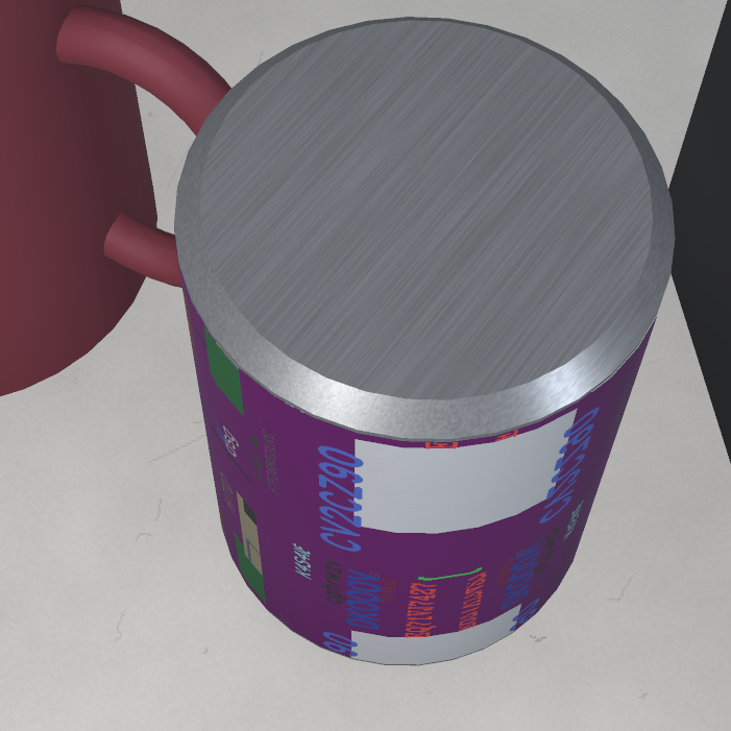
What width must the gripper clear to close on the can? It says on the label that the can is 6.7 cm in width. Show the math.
True size = 6.7 cm (as stated)
So the width is 6.7 cm.
